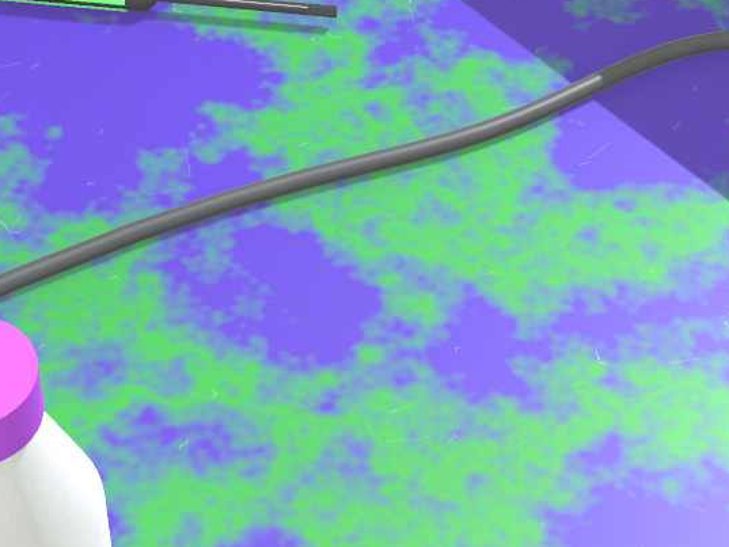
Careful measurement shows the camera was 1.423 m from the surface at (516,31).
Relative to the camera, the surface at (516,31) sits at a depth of 1.423 m.
